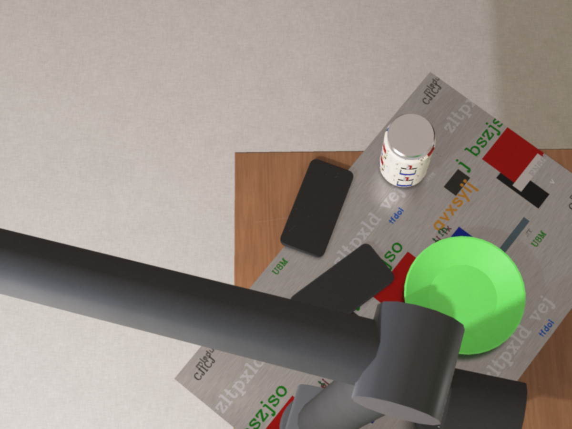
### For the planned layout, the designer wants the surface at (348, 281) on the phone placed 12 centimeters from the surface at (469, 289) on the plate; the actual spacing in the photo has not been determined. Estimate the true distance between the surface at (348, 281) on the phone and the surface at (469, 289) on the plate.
roughly 18.8 centimeters

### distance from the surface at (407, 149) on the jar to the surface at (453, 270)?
I get 21.5 centimeters.

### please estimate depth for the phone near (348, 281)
That's 181.4 centimeters.

